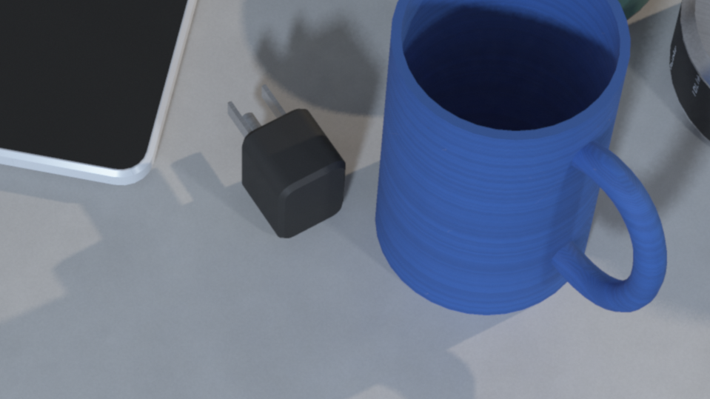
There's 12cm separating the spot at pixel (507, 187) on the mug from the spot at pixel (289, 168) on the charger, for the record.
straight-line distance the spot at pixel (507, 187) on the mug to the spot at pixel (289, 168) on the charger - 12cm
